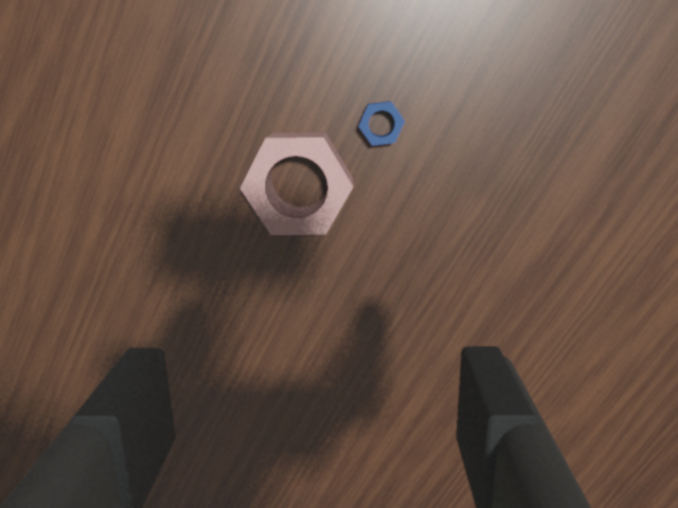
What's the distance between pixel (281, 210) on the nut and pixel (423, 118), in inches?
2.7 inches

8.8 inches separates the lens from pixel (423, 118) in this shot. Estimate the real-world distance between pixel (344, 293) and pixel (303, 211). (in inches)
1.8 inches

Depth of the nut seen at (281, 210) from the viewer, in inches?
8.7 inches

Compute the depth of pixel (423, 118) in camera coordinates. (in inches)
8.8 inches

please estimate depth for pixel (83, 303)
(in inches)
9.9 inches

